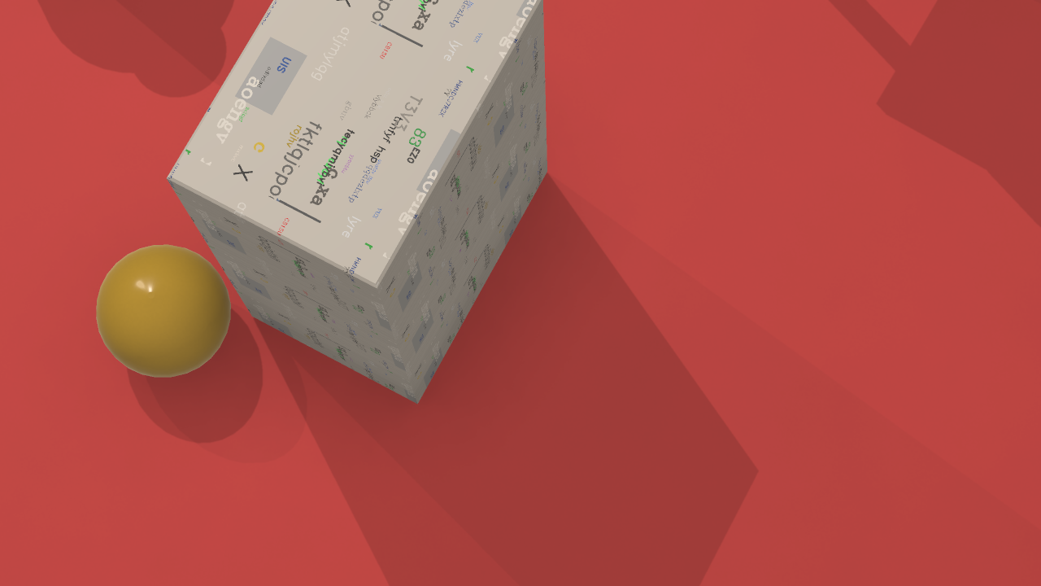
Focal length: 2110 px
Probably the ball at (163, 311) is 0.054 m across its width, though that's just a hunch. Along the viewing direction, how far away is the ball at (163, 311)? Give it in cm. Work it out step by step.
Real size ≈ 4.2 cm
Endpoints: (97, 311), (230, 311)
Size in the image = 230 − 97 = 133 px
Distance from the camera = focal length × real size ÷ size in the image = 2110 × 4.2 ÷ 133 = 66.6 cm
